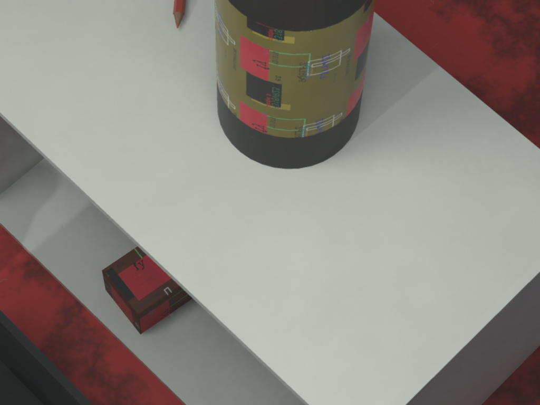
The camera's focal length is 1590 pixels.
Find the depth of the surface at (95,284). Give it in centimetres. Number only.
117
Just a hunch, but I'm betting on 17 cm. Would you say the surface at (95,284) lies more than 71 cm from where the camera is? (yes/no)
yes
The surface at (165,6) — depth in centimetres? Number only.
101
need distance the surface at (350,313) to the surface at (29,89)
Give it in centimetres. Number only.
24
